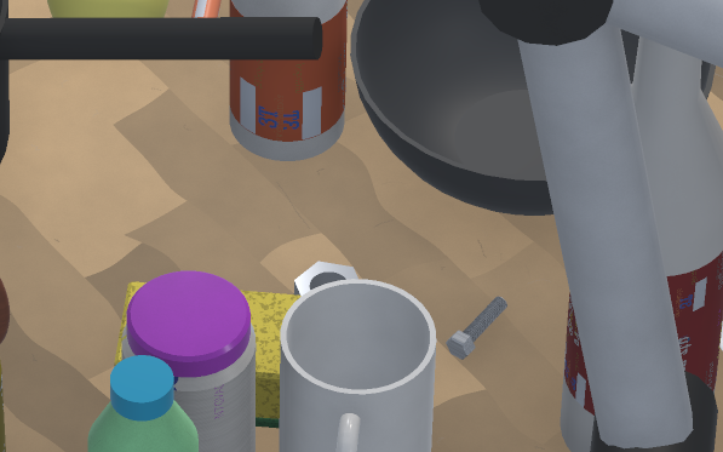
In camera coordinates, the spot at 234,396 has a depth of 2.3m.
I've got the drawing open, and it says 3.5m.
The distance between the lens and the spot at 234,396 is 3.5m.
